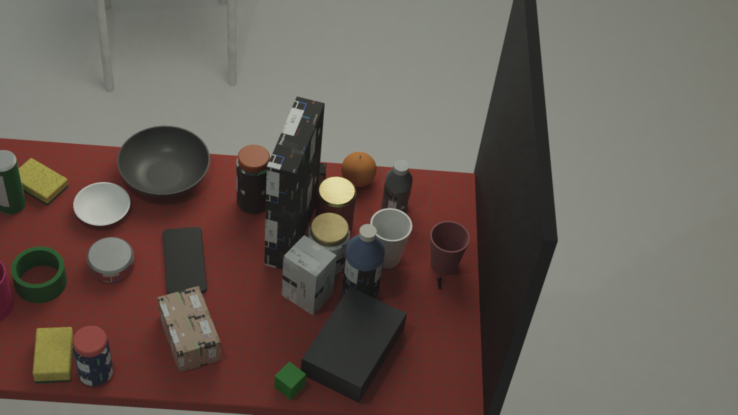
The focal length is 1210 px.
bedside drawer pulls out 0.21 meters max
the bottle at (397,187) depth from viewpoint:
2.32 meters
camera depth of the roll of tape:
2.23 meters
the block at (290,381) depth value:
2.09 meters
